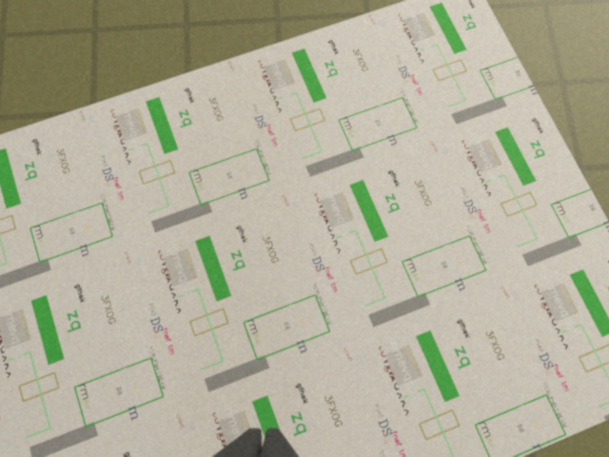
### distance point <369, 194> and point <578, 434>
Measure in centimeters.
A straight line from point <369, 194> to point <578, 434> would be 12.9 centimetres long.

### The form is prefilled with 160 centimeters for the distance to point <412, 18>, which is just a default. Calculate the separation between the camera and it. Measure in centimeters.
The depth of point <412, 18> is 32.3 centimetres.

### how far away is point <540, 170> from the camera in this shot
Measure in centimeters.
Seen from the camera, point <540, 170> lies at a depth of 29.9 centimetres.

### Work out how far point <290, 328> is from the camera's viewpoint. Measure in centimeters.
The camera is separated from point <290, 328> by 27.7 centimetres.

